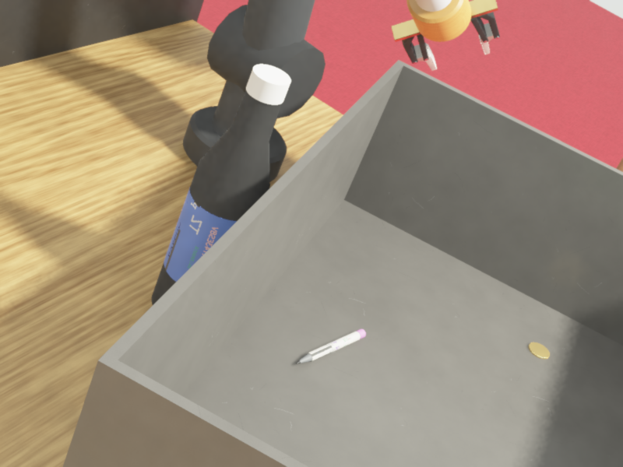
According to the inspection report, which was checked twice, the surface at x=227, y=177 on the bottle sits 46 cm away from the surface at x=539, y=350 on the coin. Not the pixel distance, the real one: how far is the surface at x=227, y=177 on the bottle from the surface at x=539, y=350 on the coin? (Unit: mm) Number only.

460

